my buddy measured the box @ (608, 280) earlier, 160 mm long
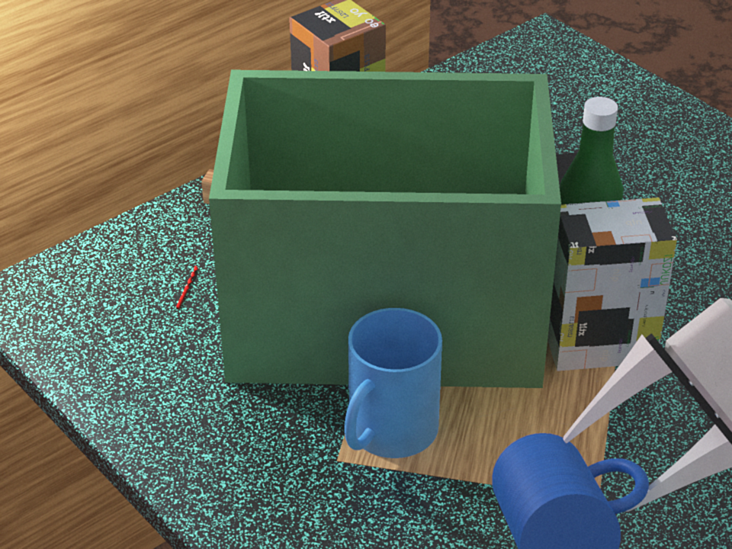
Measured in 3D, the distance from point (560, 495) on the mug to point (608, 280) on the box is 349 mm.
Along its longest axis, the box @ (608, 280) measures 160 mm.
